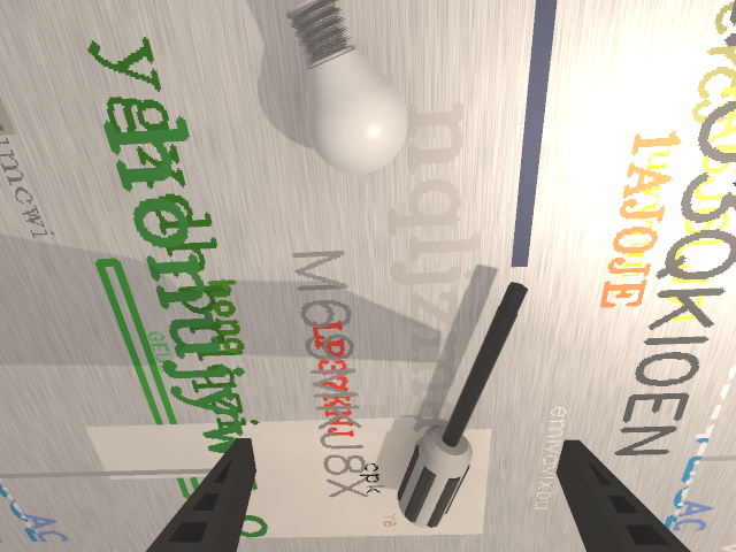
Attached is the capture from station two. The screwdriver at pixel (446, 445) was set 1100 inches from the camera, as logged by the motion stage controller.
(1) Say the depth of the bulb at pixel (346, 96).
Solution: 4.4 inches
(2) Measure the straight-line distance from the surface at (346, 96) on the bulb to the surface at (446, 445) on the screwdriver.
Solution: 5.4 inches
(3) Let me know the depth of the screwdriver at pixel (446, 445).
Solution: I think there's been a mix-up: it looks like 7.2 inches, not 1100 inches.
